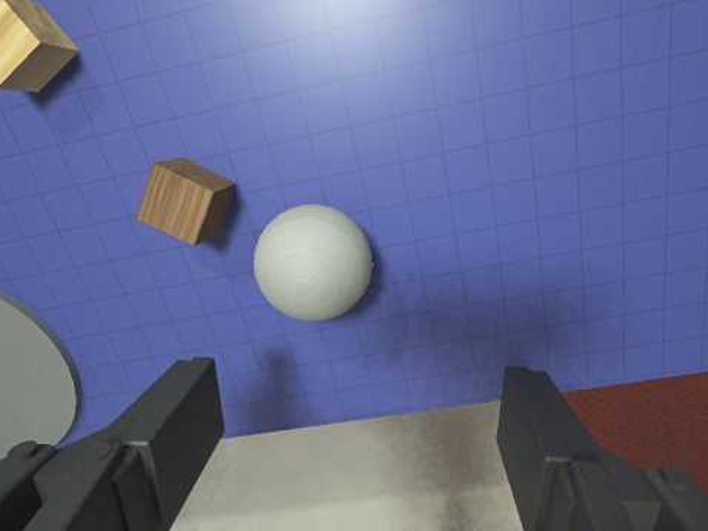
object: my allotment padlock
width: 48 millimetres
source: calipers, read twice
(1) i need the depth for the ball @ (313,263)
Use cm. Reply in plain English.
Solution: It's about 12.4 cm away.
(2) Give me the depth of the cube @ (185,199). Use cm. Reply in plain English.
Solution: 14 cm or so.
